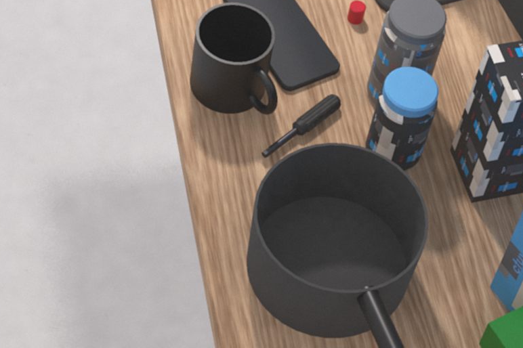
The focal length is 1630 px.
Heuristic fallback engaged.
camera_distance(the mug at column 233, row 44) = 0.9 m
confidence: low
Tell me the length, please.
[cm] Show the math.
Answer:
Distance from the camera ≈ 171.3 cm
Opposite edges: (233, 3), (233, 113)
Size in pixels = 113 - 3 = 110 px
Actual size = distance from the camera * size in pixels / focal length = 171.3 * 110 / 1630 = 11.6 cm
